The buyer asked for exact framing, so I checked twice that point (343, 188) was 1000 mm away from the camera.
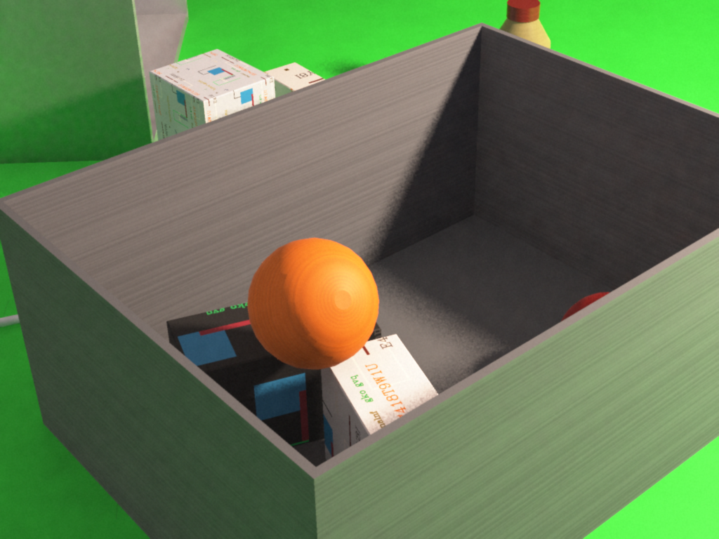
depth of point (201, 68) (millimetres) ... 1112
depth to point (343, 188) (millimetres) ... 1000
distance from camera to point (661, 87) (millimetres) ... 1388
